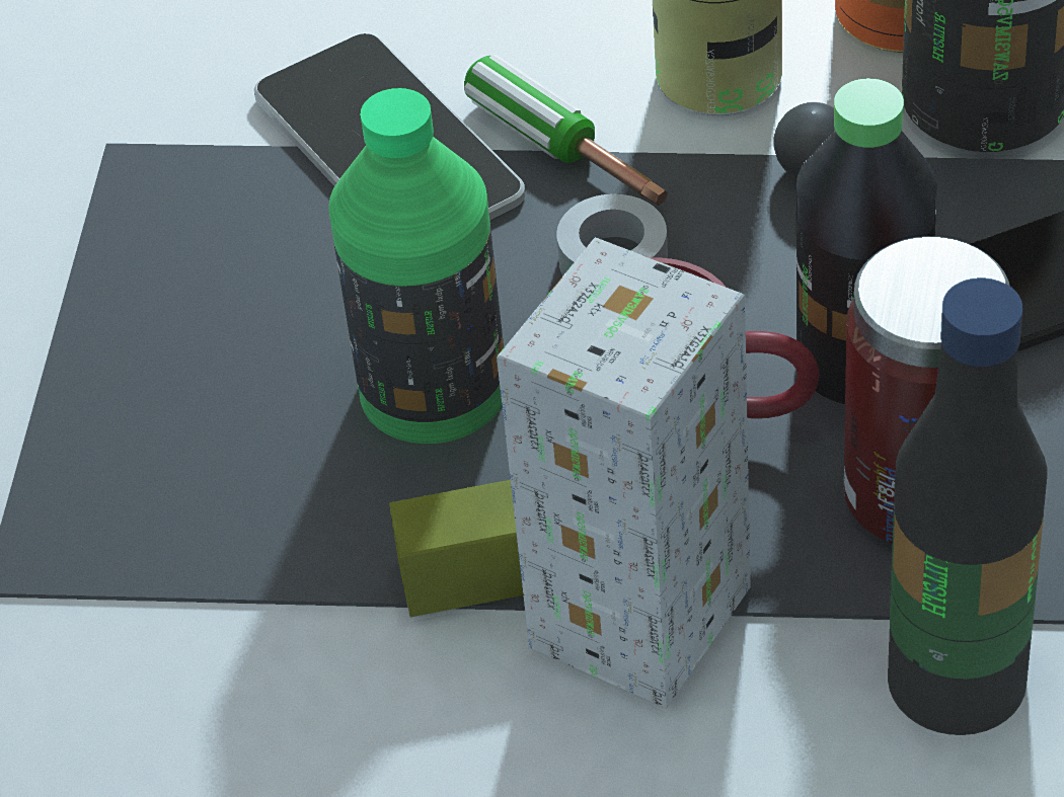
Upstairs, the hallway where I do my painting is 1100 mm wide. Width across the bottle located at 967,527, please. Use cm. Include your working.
Depth ~ 114.5 cm
Endpoints: (894, 502), (1042, 509)
Size in pixels = sqrt((1042 - 894)**2 + (509 - 502)**2) = 148 px
Focal length ~ 2910 px
Real size = depth * size in pixels / focal length = 114.5 * 148 / 2910 = 5.8 cm
